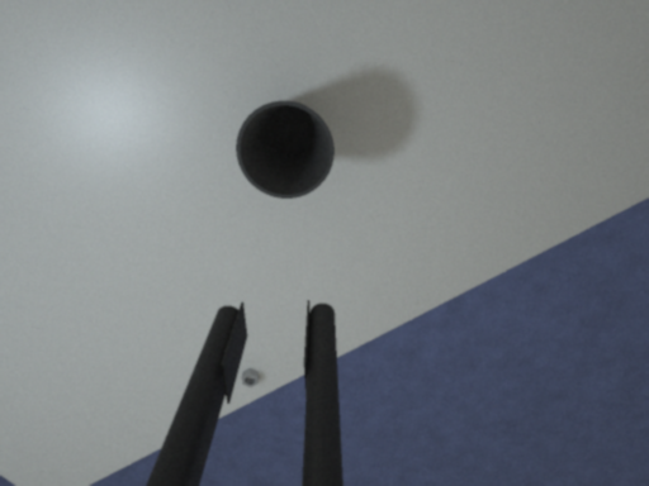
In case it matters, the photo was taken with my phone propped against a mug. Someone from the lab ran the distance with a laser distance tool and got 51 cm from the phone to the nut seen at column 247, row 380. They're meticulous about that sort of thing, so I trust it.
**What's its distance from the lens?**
51 cm

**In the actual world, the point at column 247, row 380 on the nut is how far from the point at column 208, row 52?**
36.3 cm

